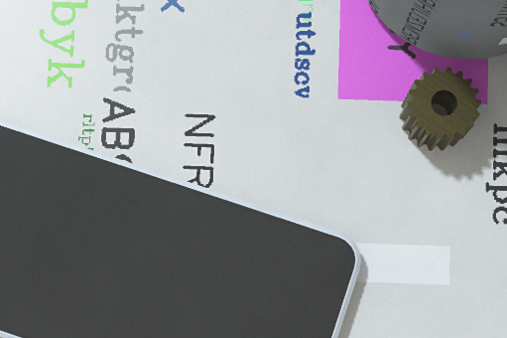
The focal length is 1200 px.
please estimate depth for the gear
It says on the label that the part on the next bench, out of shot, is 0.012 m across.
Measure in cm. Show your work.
Physical size: about 2.3 cm
Edges: (412, 87), (467, 131)
Size in pixels = sqrt((467 - 412)^2 + (131 - 87)^2) = 70 px
Depth = focal length * physical size / size in pixels = 1200 * 2.3 / 70 = 39.4 cm
